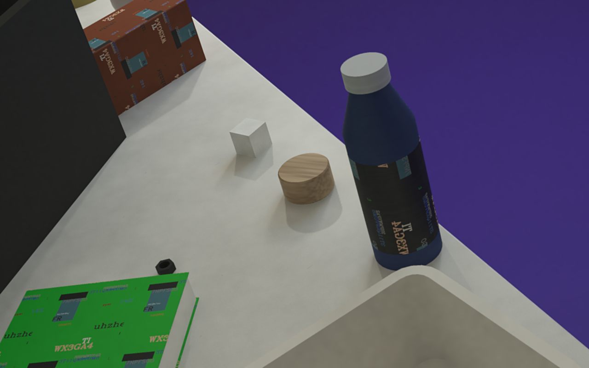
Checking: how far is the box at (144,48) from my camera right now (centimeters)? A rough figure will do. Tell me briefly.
The box at (144,48) is at a depth of 102 cm.
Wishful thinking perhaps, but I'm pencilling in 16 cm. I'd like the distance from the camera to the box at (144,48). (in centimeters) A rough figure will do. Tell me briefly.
The scene depth at the box at (144,48) is 102 cm.
